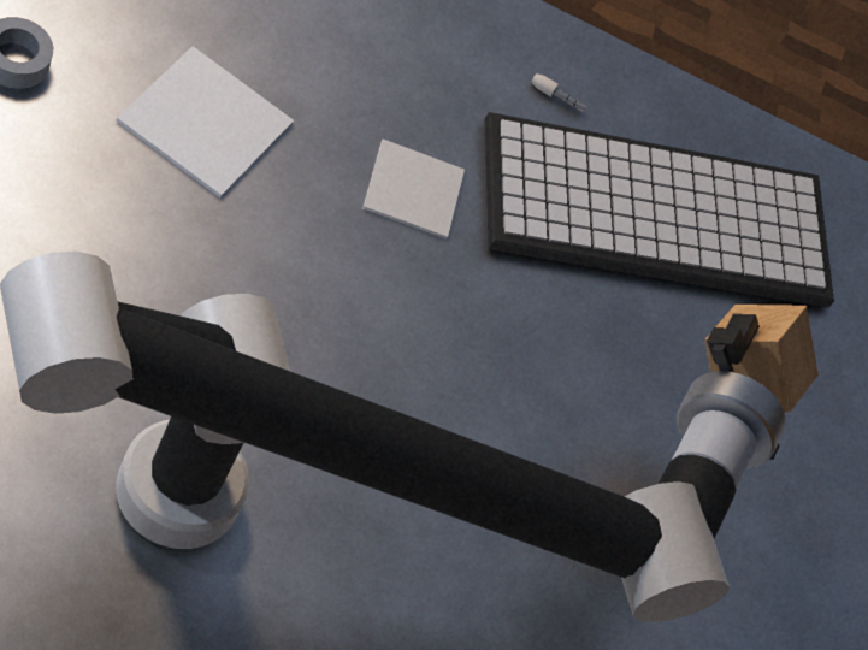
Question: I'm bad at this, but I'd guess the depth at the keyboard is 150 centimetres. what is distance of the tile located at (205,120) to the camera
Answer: It's roughly 173 centimetres from the lens.

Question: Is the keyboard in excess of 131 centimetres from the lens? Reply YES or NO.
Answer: YES

